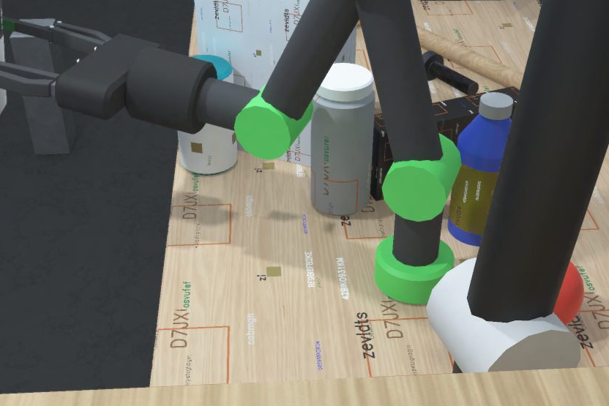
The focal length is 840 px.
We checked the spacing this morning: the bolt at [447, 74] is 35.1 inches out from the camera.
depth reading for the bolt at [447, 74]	35.1 inches
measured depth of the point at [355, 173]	27 inches
